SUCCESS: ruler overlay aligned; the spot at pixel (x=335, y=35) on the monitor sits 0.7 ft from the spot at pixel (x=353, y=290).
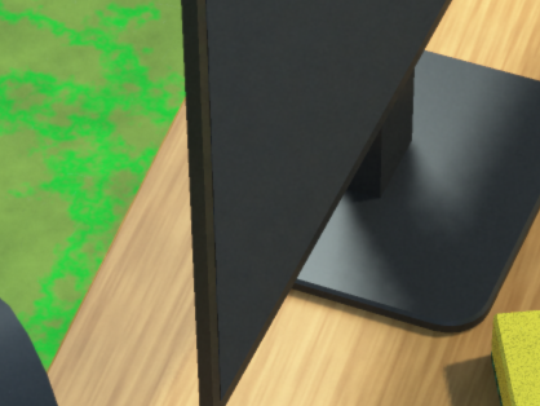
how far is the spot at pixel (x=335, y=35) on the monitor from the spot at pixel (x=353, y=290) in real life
0.7 ft.

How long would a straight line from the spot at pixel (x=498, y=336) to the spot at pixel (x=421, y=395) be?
0.2 ft.

